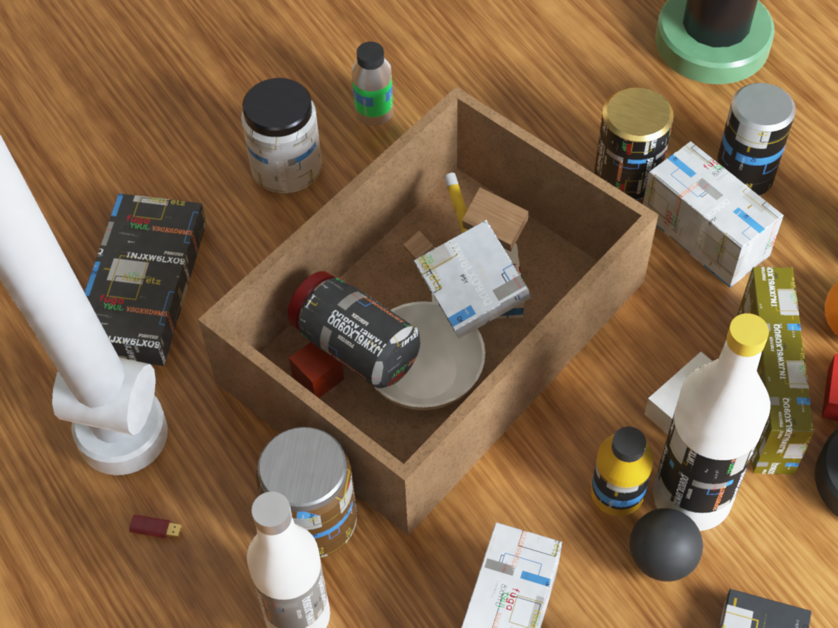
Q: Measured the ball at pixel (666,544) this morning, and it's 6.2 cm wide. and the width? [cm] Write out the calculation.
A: Physical span = 6.2 cm, as given
So the width is 6.2 cm.
